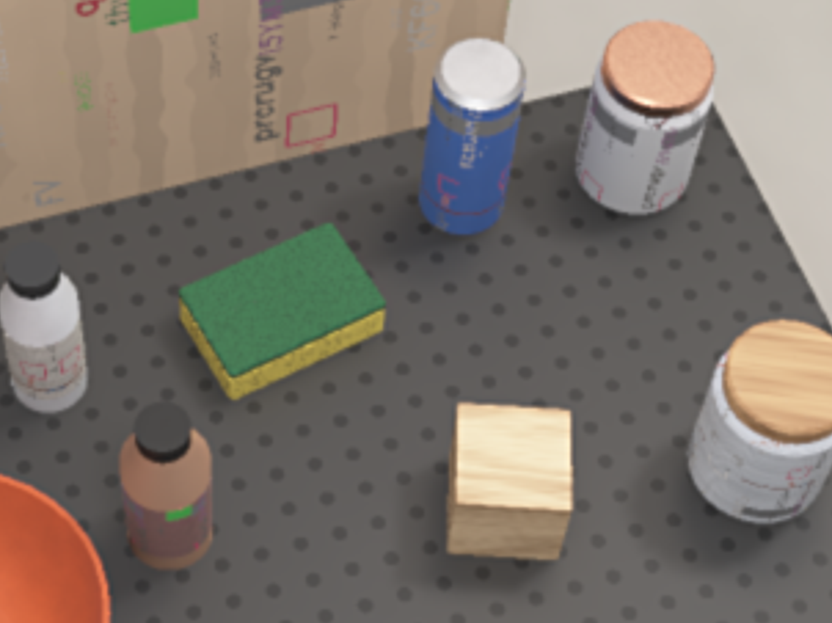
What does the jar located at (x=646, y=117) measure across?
2.7 inches.
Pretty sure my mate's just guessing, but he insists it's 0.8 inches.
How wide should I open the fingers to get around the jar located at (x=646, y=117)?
2.7 inches.
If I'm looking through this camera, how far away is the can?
47.6 inches.
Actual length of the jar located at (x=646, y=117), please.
4.8 inches.
